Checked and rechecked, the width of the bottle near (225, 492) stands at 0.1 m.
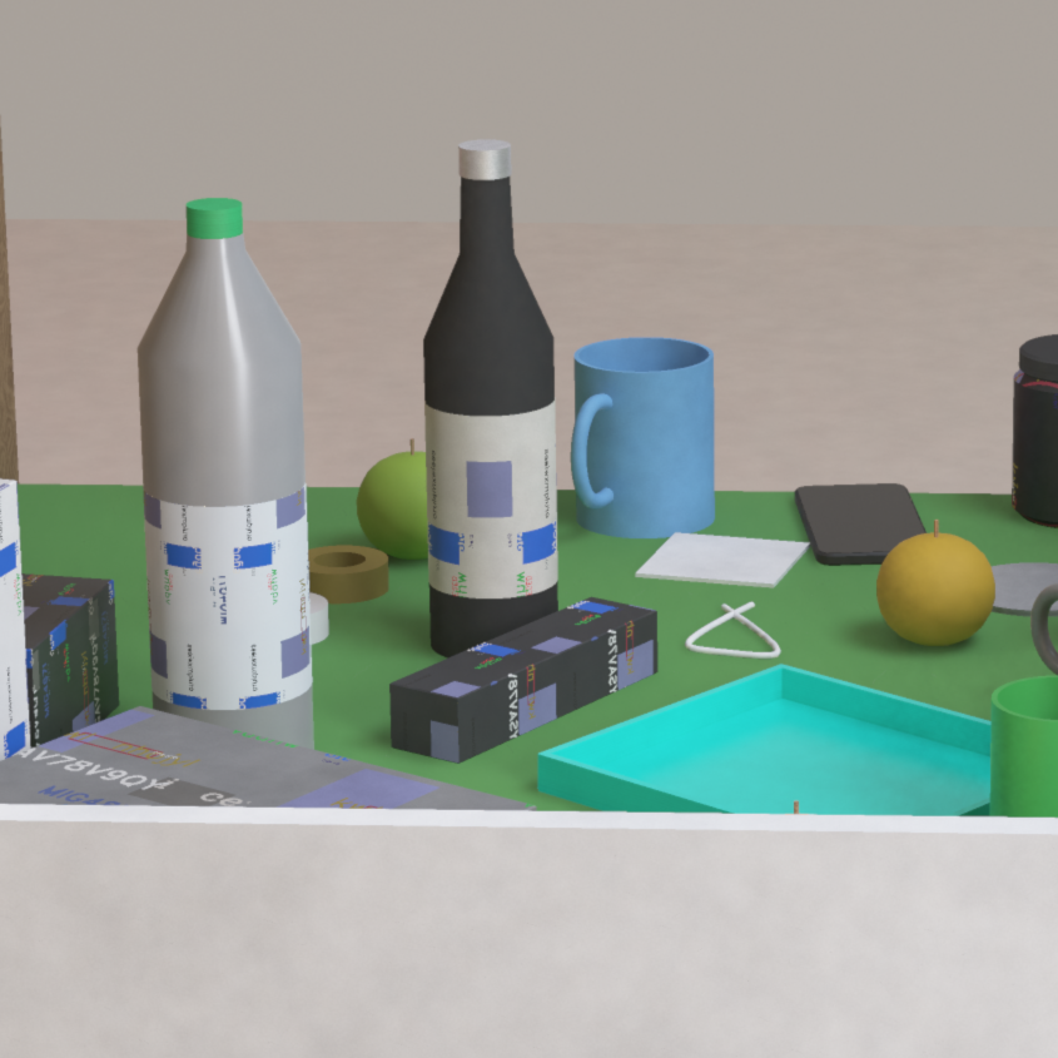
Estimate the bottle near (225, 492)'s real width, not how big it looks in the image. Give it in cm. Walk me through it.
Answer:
Physical span = 10.0 cm (as stated)
There's nothing to calculate: the width is 10.0 cm.
